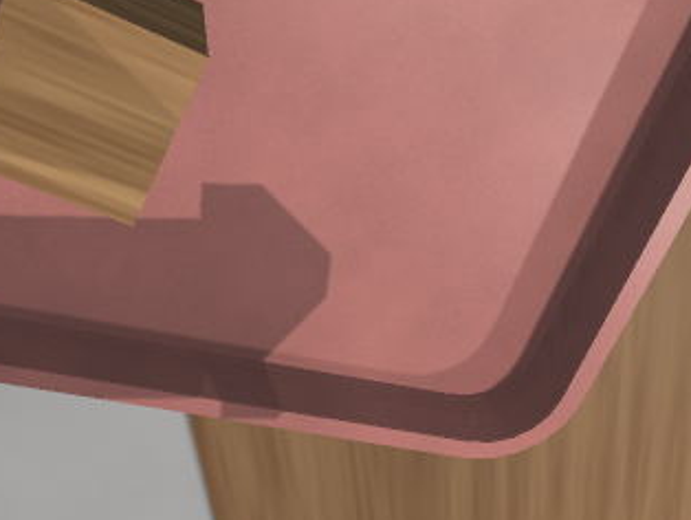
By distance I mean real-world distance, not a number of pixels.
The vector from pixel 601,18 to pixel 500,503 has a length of 13.2 centimetres.
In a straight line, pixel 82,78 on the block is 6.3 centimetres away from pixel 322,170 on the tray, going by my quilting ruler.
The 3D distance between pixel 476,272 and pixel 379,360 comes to 3 centimetres.
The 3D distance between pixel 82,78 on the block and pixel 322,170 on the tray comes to 6.3 centimetres.
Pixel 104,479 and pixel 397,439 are 8 centimetres apart.
